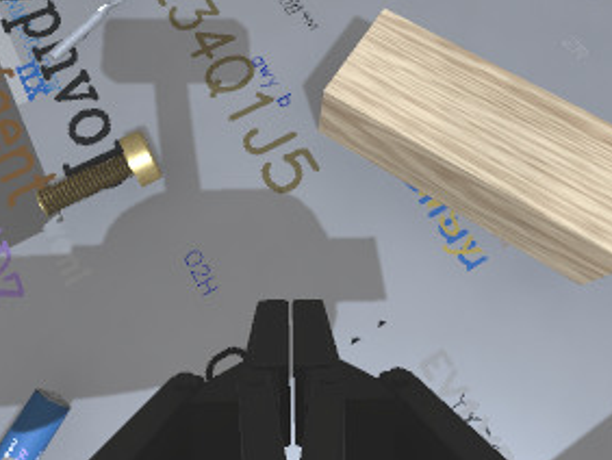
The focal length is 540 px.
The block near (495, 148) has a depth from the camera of 20.7 centimetres.
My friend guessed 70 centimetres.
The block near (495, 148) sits 20.7 centimetres from the camera.
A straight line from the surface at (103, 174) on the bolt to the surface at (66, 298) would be 5.1 centimetres long.
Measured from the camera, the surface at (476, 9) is 27 centimetres away.
